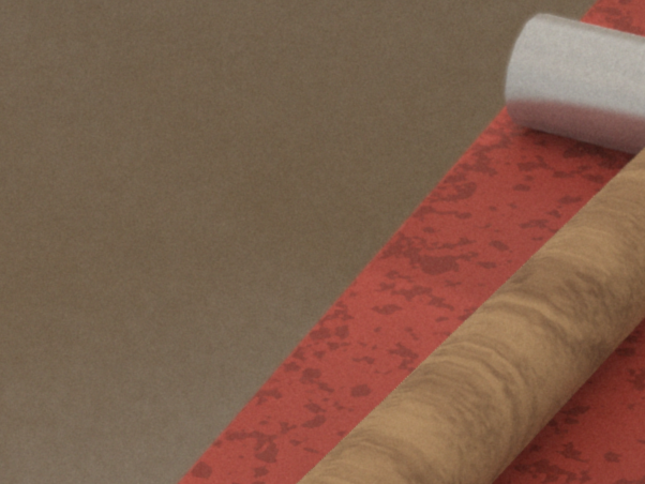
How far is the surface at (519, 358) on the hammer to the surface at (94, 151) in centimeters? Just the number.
218.8
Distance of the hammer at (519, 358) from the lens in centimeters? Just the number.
47.6
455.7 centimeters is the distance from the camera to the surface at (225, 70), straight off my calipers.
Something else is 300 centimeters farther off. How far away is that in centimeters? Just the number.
755.7
